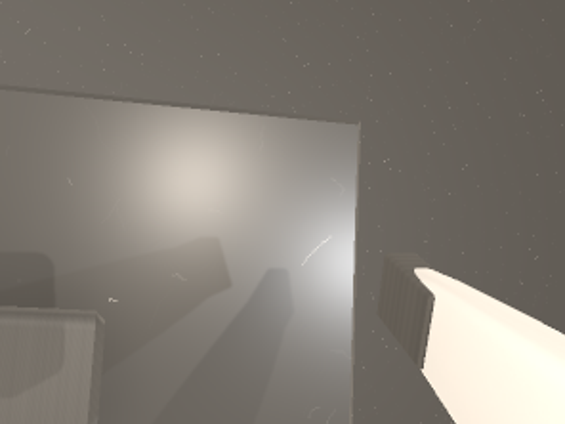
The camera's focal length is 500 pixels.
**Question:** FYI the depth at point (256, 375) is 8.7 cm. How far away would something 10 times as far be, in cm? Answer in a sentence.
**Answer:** It works out to 87 cm.

